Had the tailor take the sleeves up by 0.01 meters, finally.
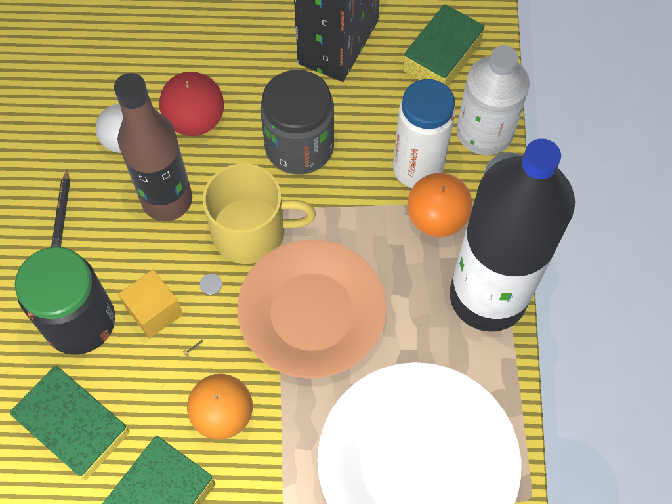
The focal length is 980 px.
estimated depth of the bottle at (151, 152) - 1.003 meters.
